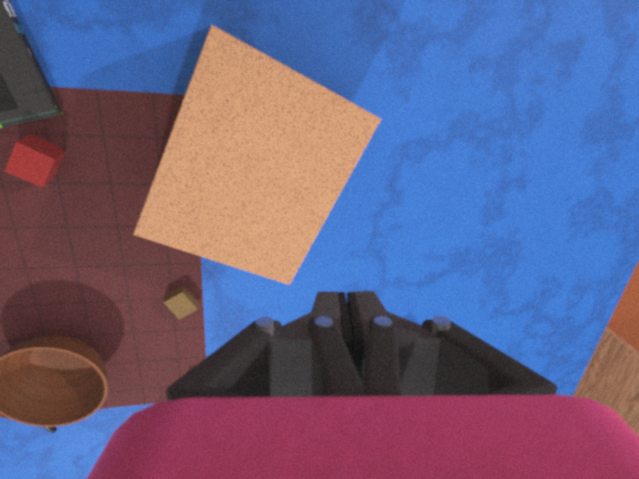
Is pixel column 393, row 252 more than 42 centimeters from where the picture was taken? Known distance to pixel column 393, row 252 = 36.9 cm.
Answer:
no
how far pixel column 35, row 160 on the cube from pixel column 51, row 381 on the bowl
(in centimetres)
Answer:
20.7 centimeters
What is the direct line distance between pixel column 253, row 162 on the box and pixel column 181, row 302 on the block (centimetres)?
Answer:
15.8 centimeters
